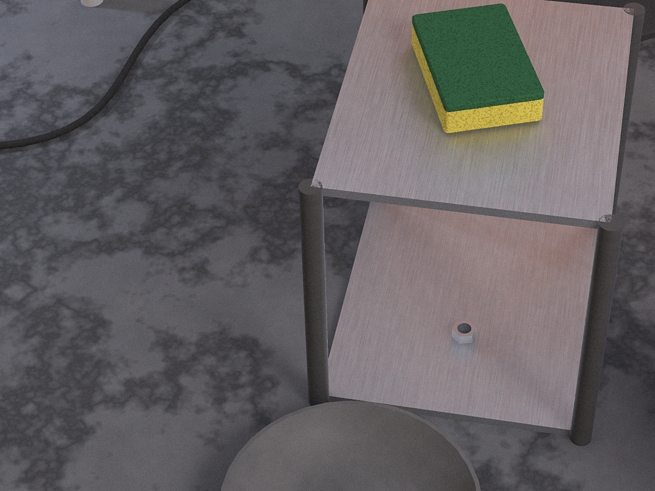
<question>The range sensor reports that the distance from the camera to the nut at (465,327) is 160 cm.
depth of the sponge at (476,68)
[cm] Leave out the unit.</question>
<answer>141.3</answer>
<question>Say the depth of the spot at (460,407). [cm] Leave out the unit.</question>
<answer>153.3</answer>
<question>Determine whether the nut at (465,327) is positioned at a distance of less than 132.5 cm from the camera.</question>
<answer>no</answer>
